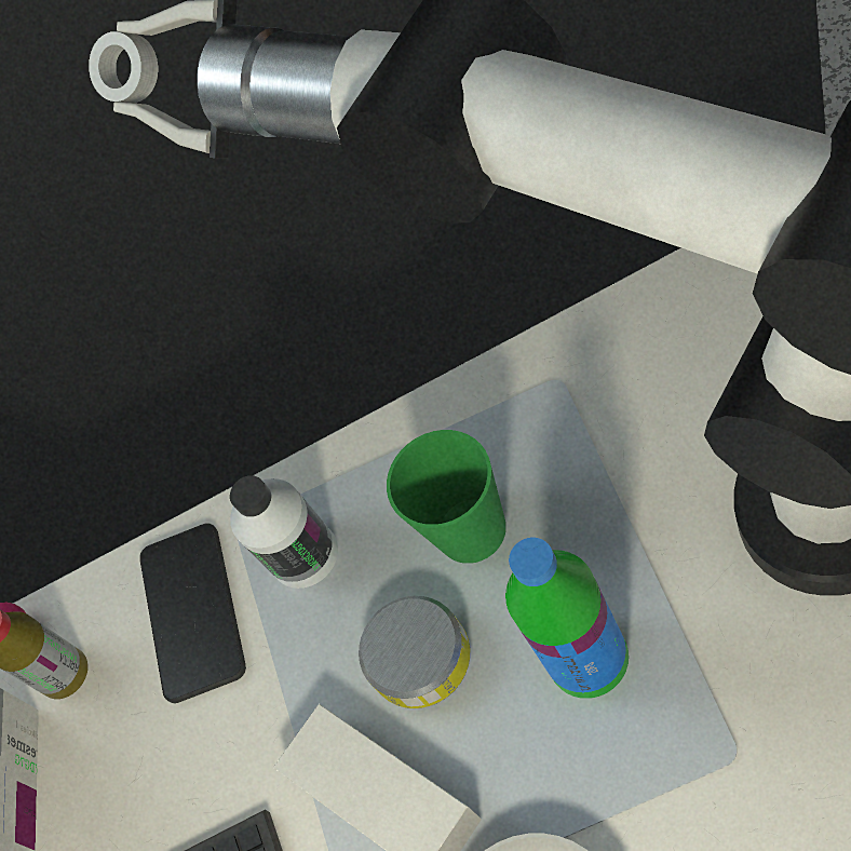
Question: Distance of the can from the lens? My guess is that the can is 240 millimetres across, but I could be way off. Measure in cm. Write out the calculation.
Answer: Real span ≈ 8.9 cm
Edges: (376, 613), (453, 691)
Span in pixels = sqrt((453 - 376)^2 + (691 - 613)^2) = 110 px
Focal length ≈ 1420 px
Distance = focal length * real span / span in pixels = 1420 * 8.9 / 110 = 114.9 cm
